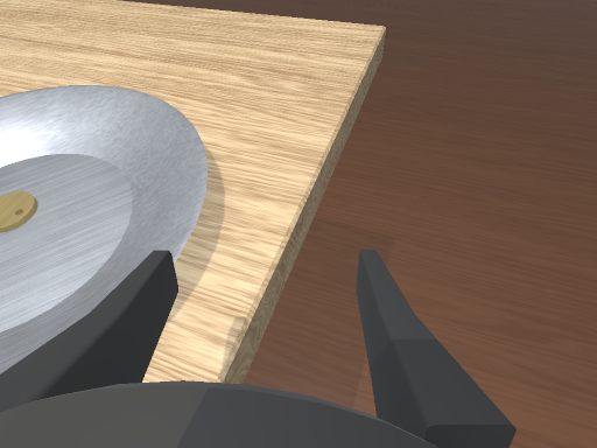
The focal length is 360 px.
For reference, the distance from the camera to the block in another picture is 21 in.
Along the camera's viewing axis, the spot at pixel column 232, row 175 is 8 in out.
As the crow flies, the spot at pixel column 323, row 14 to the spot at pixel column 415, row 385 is 97 in.
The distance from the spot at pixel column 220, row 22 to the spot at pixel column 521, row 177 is 49 in.
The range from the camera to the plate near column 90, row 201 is 7 in.
